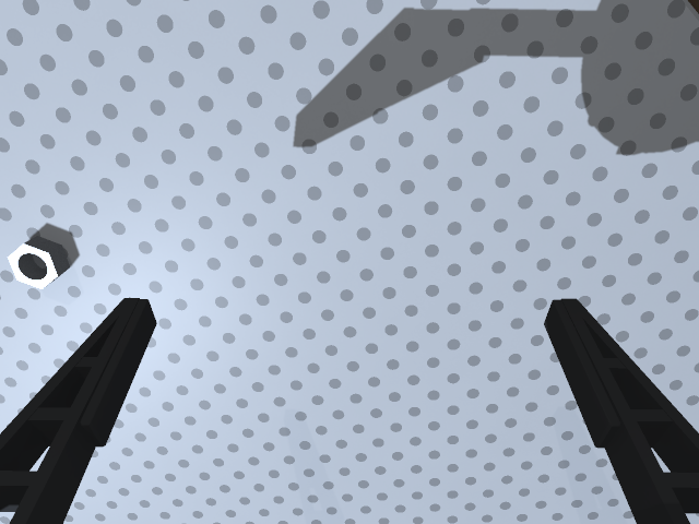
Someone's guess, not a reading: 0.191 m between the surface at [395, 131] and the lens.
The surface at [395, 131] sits 0.163 m from the camera.
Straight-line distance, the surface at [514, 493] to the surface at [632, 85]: 0.179 m.
